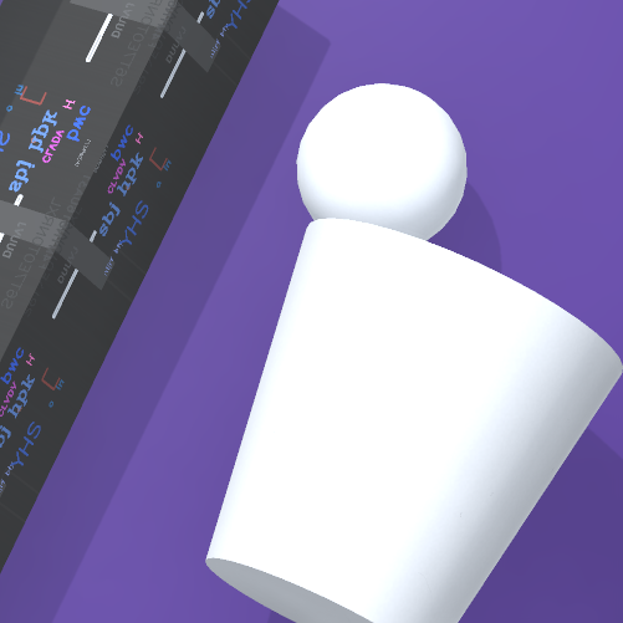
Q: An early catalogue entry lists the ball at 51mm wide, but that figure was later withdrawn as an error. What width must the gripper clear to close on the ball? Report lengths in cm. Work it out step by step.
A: Distance from the camera ≈ 95.6 cm
Edges: (301, 142), (465, 173)
Size in pixels = √((465 − 301)² + (173 − 142)²) = 167 px
Focal length ≈ 4110 px
Physical size = distance from the camera × size in pixels / focal length = 95.6 × 167 / 4110 = 3.9 cm
